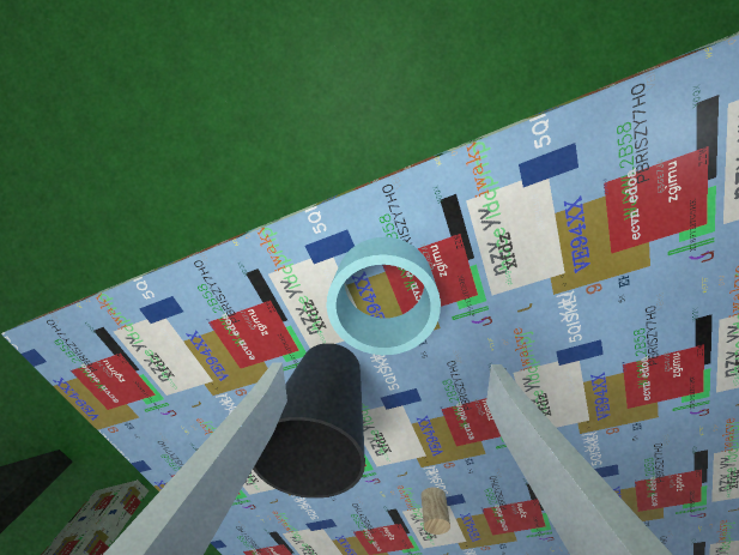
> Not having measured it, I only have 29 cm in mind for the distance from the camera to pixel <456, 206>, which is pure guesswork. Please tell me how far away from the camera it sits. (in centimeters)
Roughly 25.4 cm
